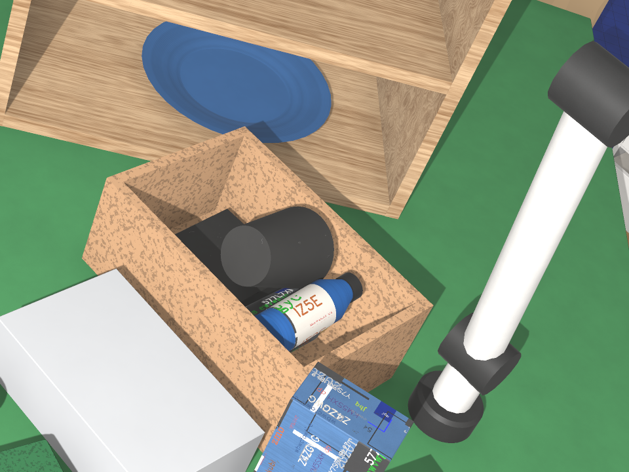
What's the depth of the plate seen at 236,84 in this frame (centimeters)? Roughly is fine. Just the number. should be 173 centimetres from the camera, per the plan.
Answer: 171
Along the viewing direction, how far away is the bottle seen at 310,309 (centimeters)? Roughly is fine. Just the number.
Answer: 134
